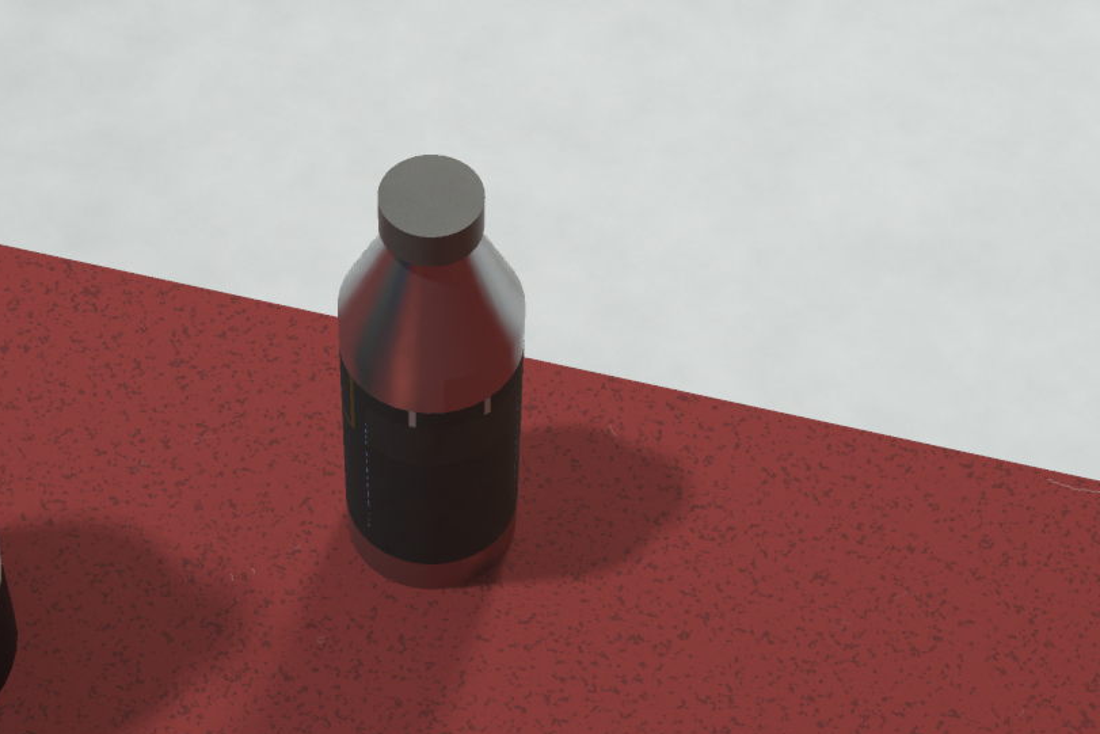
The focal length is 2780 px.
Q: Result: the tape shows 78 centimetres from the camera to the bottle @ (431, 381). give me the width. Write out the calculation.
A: Distance = 78.0 cm (from the question)
Edge pixels: (341, 371), (522, 371)
Span in pixels = 522 - 341 = 181 px
Real span = distance * span in pixels / focal length = 78.0 * 181 / 2780 = 5.1 cm
